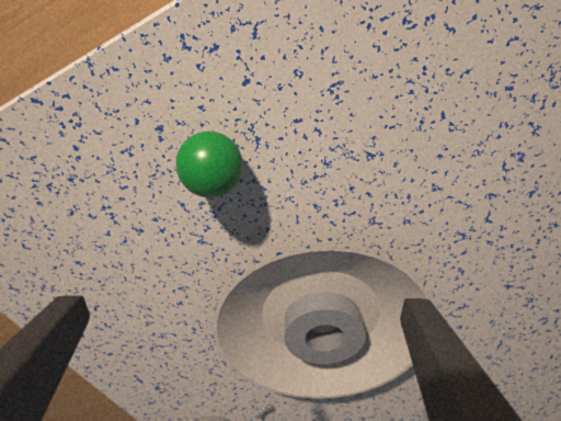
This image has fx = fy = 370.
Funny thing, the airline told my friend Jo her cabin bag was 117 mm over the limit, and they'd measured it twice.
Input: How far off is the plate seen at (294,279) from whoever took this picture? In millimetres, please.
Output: about 289 mm
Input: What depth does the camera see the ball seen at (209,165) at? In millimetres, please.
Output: about 202 mm
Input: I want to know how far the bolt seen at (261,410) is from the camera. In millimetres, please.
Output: about 382 mm
